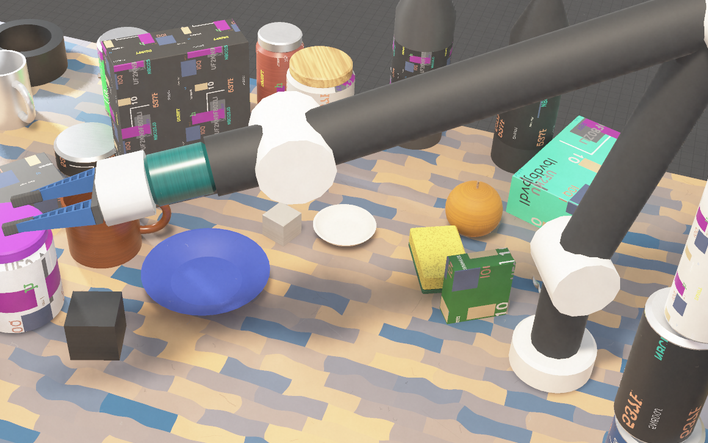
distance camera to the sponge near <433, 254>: 116 cm.
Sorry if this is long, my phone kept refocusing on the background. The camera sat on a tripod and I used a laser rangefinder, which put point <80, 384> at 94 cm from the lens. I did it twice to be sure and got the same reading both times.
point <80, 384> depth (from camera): 94 cm.
